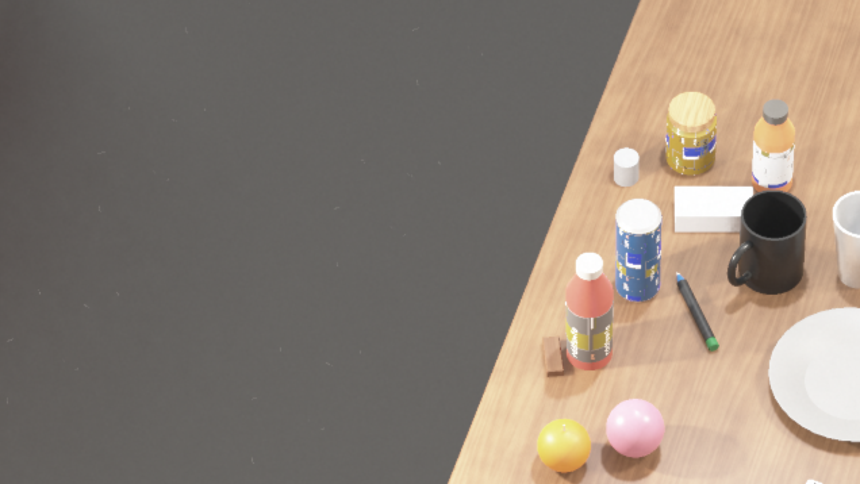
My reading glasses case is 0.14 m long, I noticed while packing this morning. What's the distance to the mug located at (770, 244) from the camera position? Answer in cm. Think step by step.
Real size ≈ 12.3 cm
Edges: (760, 293), (783, 191)
Size in pixels = √((783 − 760)² + (293 − 191)²) = 105 px
Focal length ≈ 4270 px
Depth = focal length × real size / size in pixels = 4270 × 12.3 / 105 = 500.2 cm
